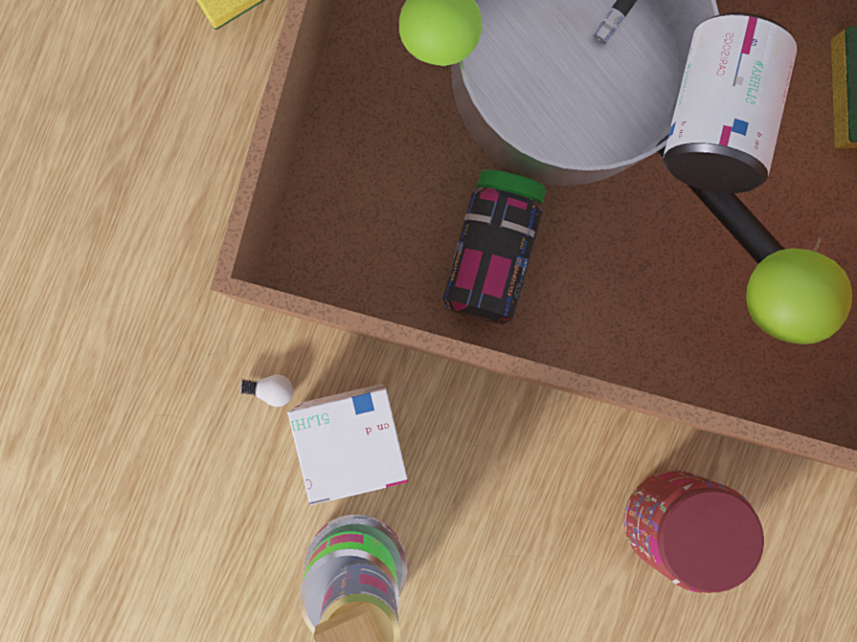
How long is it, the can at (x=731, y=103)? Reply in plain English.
About 5in.

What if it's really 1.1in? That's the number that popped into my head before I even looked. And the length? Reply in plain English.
It's about 5in long.

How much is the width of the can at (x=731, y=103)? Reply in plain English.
Just about 2.8in.

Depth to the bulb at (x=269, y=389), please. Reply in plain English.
I'd estimate 44in.

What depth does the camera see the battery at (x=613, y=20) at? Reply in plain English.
Maybe 44in.

